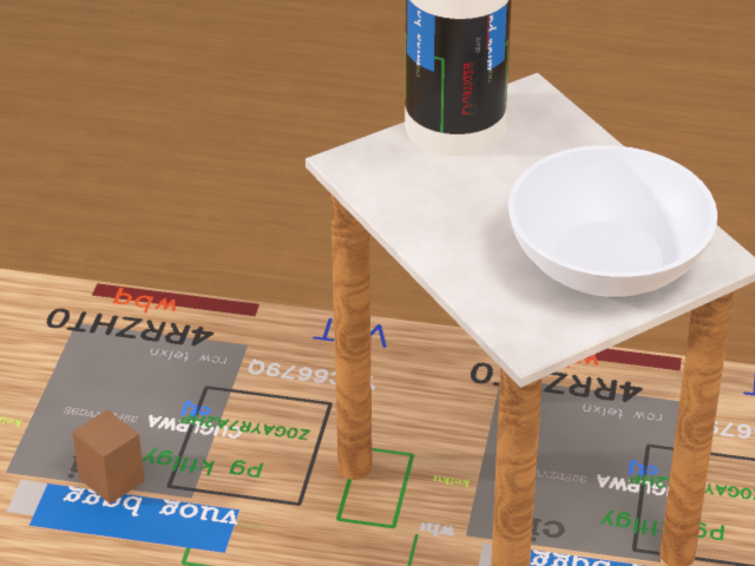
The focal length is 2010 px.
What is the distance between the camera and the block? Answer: 123.3 centimeters
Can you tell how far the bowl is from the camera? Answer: 109.5 centimeters
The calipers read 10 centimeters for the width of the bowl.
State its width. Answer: 10 centimeters
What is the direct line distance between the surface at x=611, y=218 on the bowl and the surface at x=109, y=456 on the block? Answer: 33.6 centimeters
